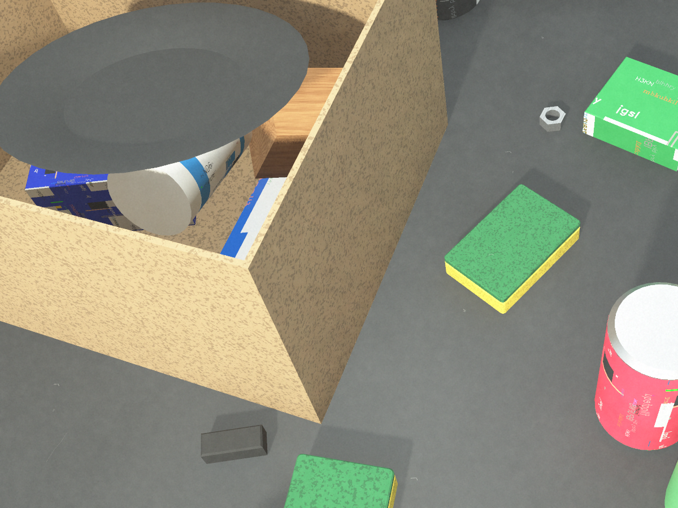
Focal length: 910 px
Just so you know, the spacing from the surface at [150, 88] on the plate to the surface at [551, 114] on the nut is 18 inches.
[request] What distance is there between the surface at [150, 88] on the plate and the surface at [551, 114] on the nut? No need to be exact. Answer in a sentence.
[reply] Measured point to point, the surface at [150, 88] on the plate and the surface at [551, 114] on the nut are 18 inches apart.
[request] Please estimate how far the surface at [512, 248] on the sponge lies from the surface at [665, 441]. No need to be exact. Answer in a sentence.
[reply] From the surface at [512, 248] on the sponge to the surface at [665, 441] it is 9 inches.
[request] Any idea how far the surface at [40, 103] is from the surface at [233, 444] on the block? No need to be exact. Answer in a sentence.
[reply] The vector from the surface at [233, 444] on the block to the surface at [40, 103] has a length of 15 inches.
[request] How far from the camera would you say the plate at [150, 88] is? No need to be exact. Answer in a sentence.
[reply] The range from the camera to the plate at [150, 88] is 34 inches.
